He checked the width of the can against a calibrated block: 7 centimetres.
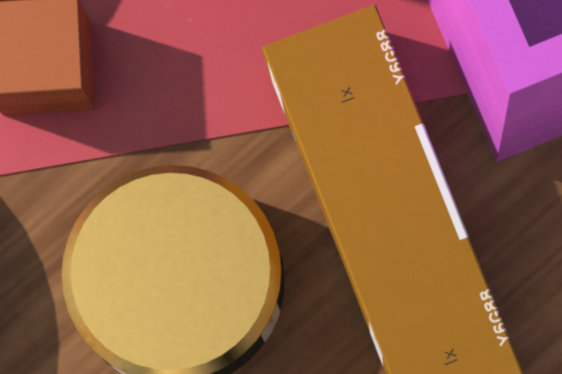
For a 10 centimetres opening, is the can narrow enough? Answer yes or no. Yes.
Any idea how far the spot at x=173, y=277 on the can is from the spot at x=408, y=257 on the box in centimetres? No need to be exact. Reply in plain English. I get 7 centimetres.
